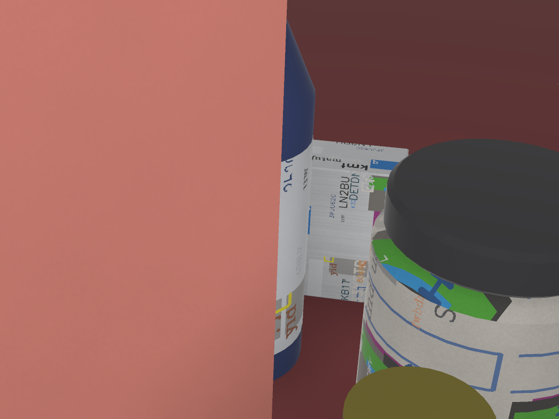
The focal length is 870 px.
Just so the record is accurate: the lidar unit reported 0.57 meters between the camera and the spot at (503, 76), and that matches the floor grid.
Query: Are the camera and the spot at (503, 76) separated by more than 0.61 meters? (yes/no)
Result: no
